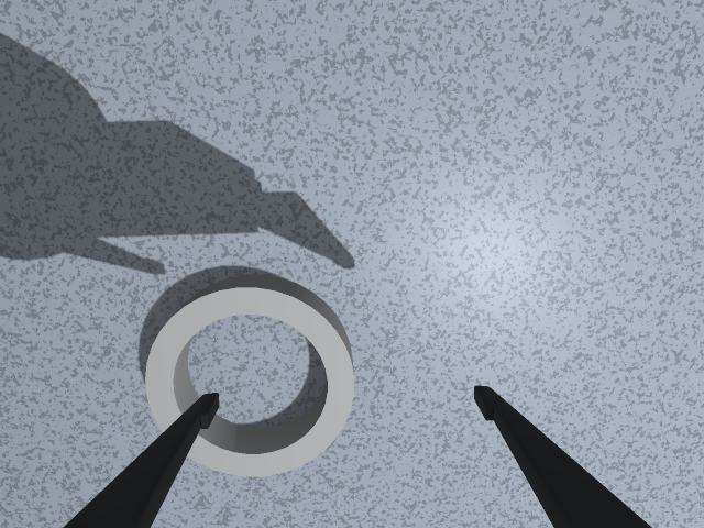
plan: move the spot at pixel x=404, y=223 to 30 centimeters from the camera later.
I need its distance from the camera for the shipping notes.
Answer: 24 centimeters
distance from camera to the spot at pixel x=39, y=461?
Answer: 27 centimeters
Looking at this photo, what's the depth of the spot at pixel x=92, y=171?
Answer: 23 centimeters
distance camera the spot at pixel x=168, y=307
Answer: 25 centimeters
